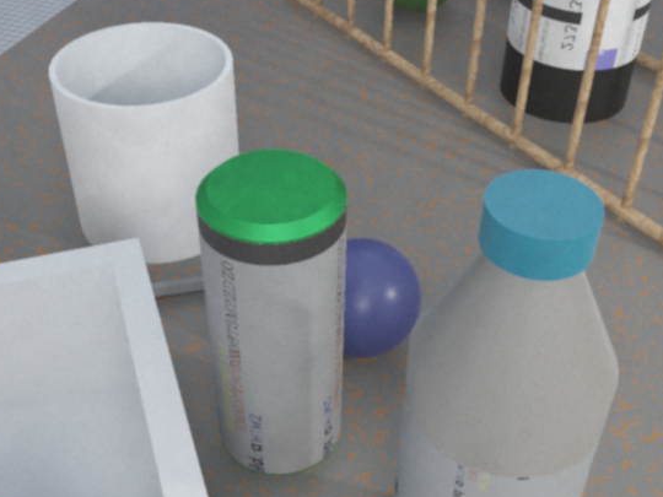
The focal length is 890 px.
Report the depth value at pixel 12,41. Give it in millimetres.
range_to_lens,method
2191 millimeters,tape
2191

